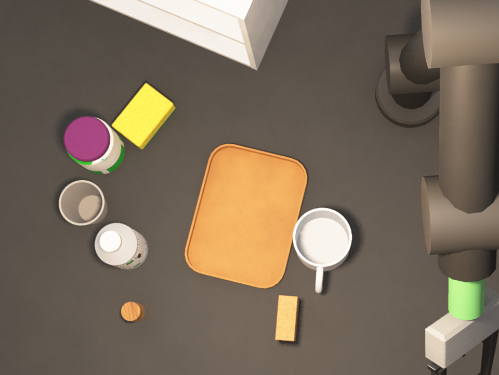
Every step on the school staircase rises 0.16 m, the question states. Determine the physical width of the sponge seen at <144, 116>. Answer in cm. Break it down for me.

Distance ≈ 169.4 cm
Edge pixels: (126, 138), (161, 95)
Apparent span = √((161 - 126)² + (138 - 95)²) = 55 px
Focal length ≈ 1090 px
Real span = distance · apparent span / focal length = 169.4 · 55 / 1090 = 8.5 cm
